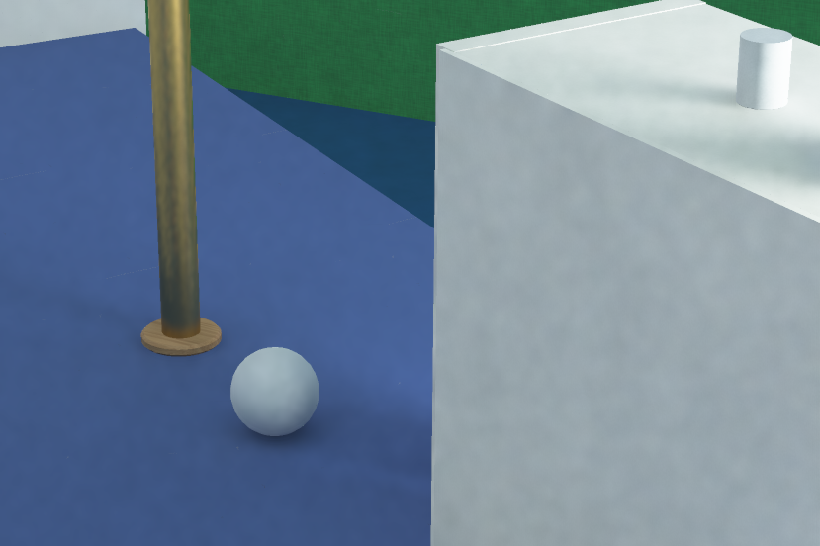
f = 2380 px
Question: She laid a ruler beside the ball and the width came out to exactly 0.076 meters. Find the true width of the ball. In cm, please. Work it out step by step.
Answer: Real size ~ 7.6 cm (given)
Answer: 7.6 cm
